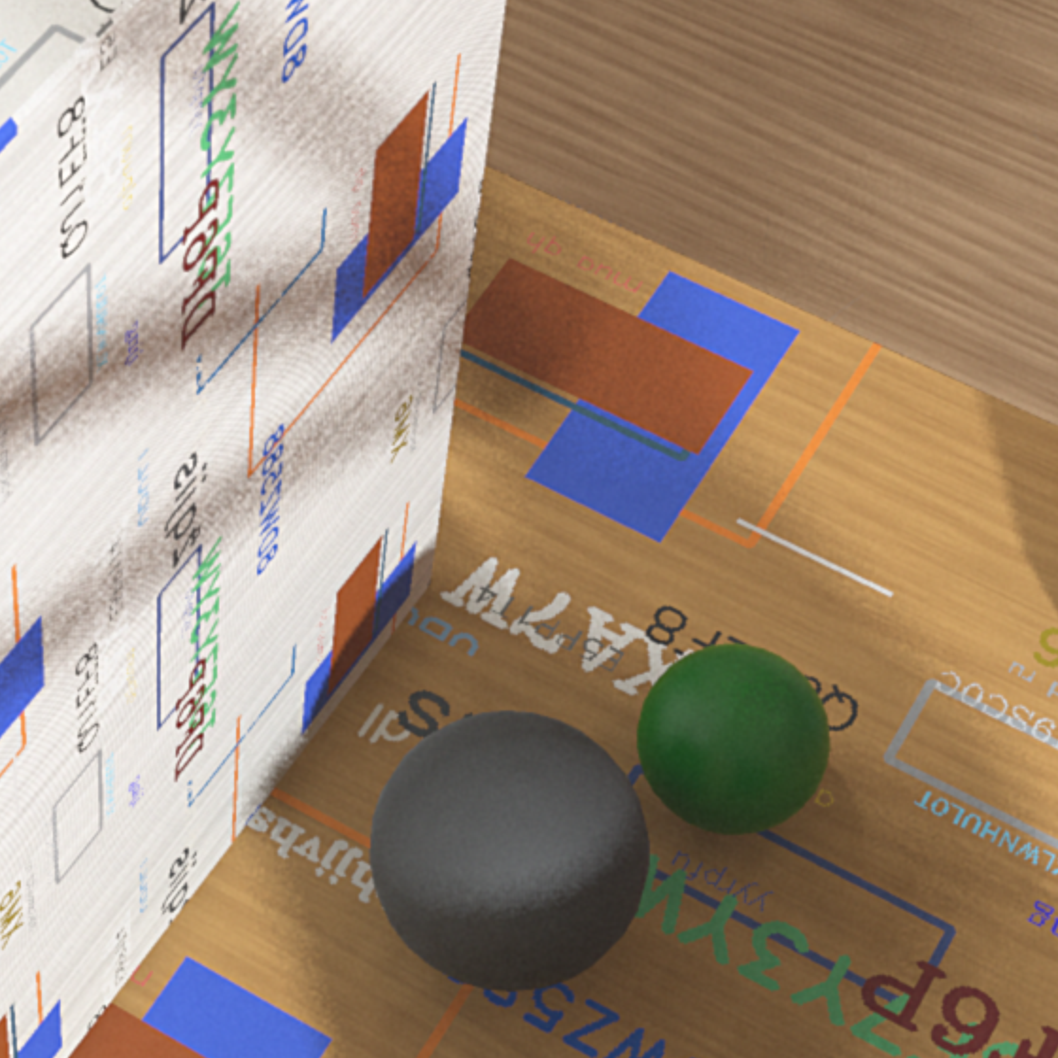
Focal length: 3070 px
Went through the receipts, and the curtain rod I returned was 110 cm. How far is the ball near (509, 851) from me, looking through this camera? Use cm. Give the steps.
True span ≈ 4.1 cm
Opposite edges: (409, 751), (607, 949)
Span in the image = sqrt((607 - 409)^2 + (949 - 751)^2) = 280 px
Depth = focal length * true span / span in the image = 3070 * 4.1 / 280 = 45.0 cm
